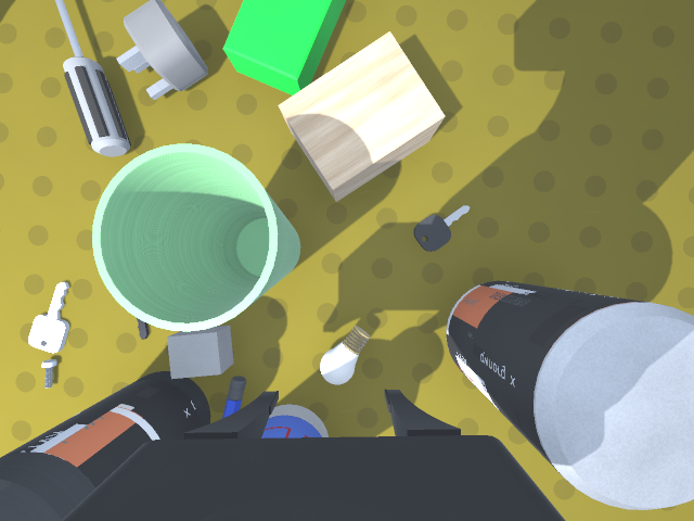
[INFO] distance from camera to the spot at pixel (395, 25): 21.2 centimetres
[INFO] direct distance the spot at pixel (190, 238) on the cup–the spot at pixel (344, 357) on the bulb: 11.6 centimetres
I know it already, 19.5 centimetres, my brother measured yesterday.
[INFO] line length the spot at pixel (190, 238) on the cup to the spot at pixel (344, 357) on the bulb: 19.5 centimetres
